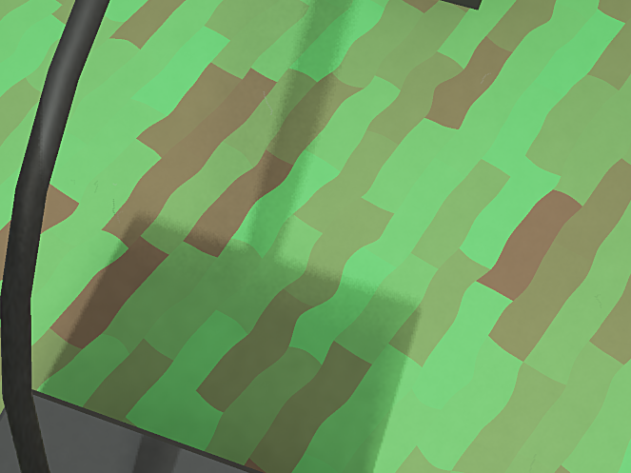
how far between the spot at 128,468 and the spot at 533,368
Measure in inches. 5.6 inches
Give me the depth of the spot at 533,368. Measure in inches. 14.2 inches
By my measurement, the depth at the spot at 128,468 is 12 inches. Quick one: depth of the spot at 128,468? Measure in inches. 12 inches
